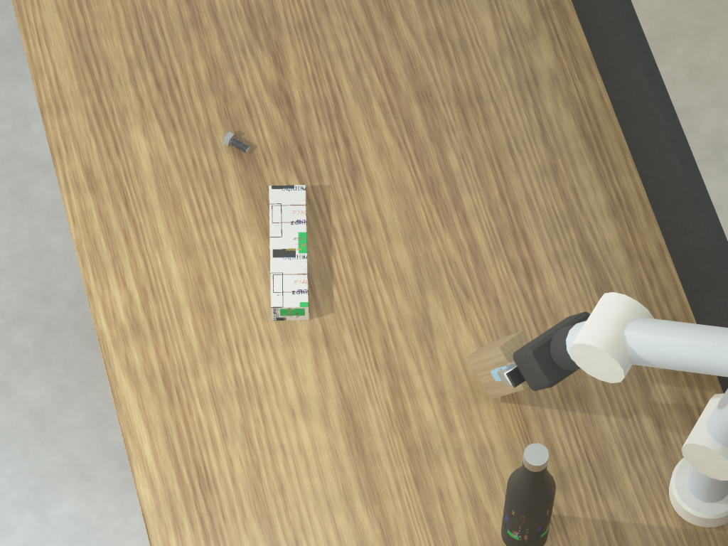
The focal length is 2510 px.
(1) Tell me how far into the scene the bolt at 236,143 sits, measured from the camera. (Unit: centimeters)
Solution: 347 cm
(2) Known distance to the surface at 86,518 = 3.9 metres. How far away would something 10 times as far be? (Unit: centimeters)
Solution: 3900 cm
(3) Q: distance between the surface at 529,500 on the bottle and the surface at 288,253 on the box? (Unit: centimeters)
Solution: 53 cm
